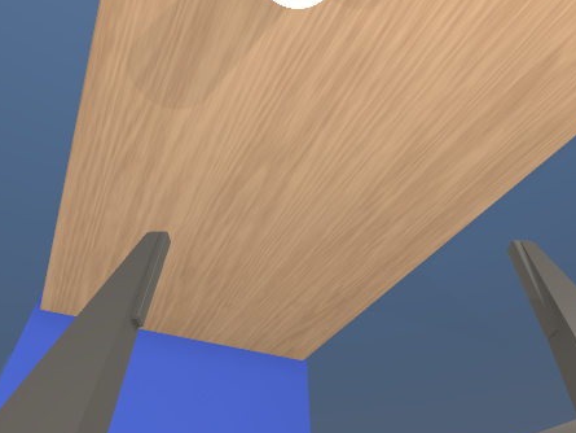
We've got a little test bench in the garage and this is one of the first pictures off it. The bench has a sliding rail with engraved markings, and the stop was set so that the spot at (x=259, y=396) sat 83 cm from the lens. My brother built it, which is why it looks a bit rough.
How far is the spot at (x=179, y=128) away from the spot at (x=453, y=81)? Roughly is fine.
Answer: I get 31 cm.
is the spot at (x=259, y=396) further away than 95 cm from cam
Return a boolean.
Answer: False
